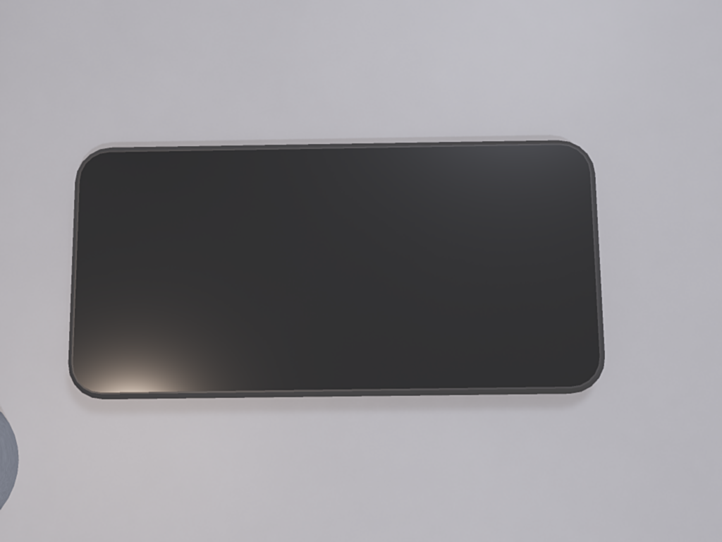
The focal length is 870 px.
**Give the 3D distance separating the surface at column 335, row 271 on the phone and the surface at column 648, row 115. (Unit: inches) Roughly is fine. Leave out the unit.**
4

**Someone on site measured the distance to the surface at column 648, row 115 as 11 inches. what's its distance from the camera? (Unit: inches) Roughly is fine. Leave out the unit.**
11

